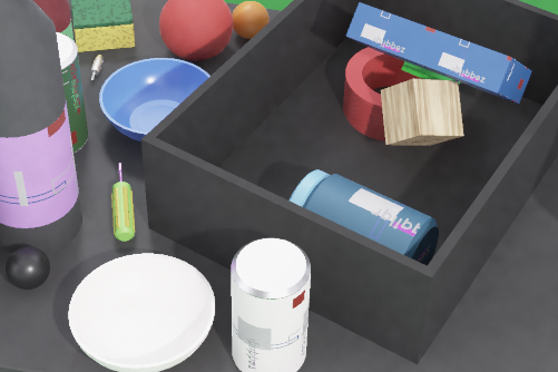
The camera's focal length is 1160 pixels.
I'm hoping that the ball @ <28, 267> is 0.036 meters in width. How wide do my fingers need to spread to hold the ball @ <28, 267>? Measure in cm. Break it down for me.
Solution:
Distance ≈ 105.4 cm
Edge pixels: (6, 267), (49, 267)
Span in pixels = 49 - 6 = 43 px
Real span = distance × span in pixels / focal length = 105.4 × 43 / 1160 = 3.9 cm
